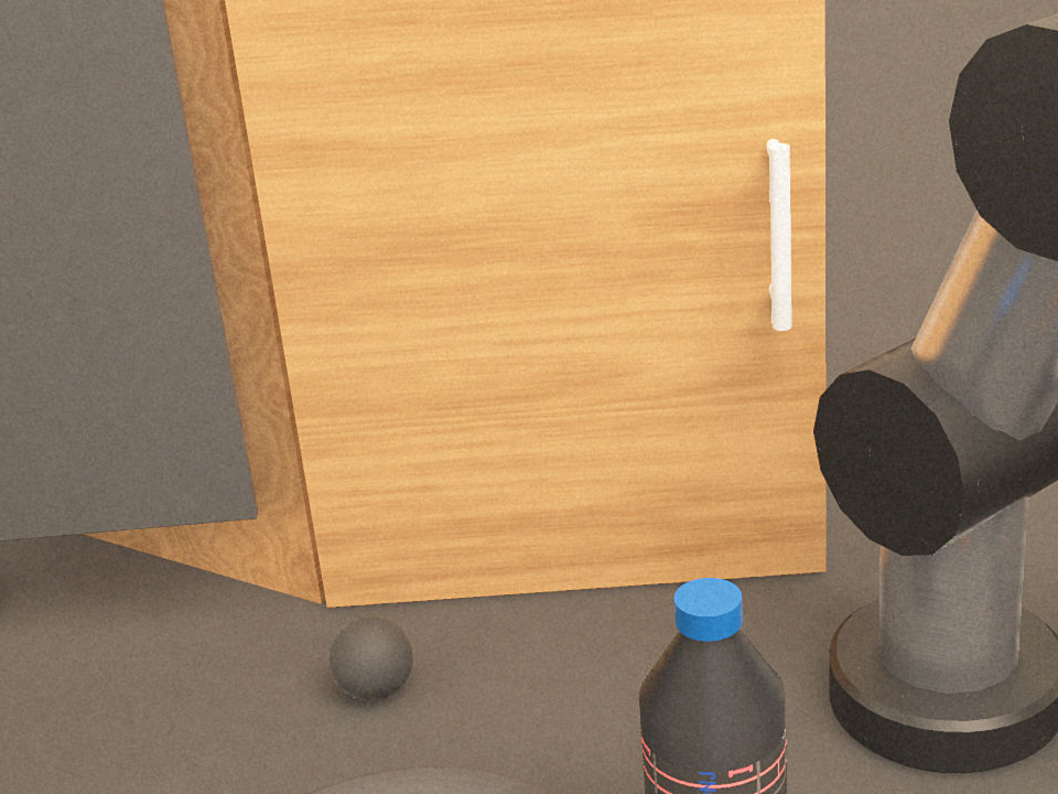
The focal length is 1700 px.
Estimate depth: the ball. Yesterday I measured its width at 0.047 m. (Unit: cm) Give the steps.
Actual size ≈ 4.7 cm (as stated)
Endpoints: (328, 658), (412, 658)
Apparent size = 412 - 328 = 84 px
Depth = focal length * actual size / apparent size = 1700 * 4.7 / 84 = 95.1 cm
